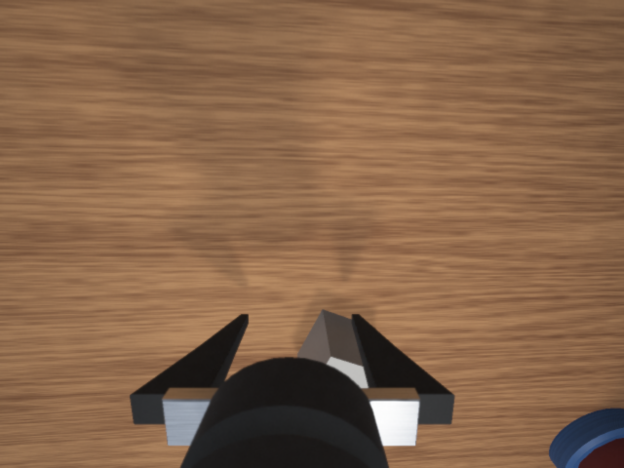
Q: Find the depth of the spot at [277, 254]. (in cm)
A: 17.8 cm
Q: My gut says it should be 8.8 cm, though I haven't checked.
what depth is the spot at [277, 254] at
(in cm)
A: 17.8 cm
